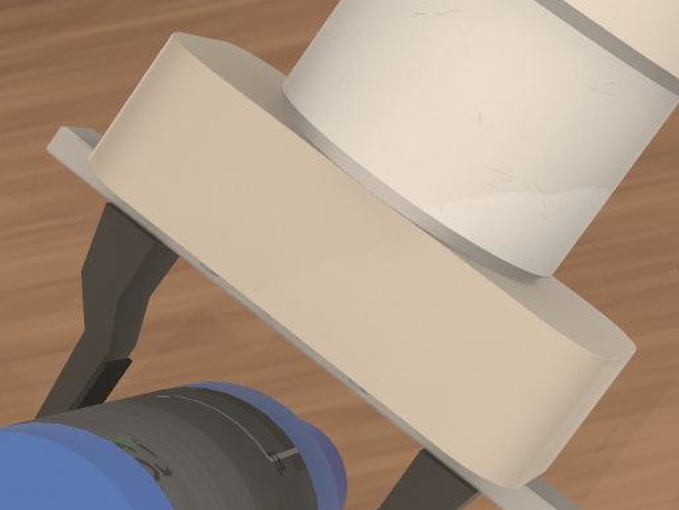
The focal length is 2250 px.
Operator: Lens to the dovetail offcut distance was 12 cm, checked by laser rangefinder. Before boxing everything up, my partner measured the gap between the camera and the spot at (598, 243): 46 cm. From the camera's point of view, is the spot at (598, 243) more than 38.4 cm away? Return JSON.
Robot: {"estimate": true}
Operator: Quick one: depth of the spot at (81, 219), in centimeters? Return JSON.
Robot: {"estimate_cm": 45.8}
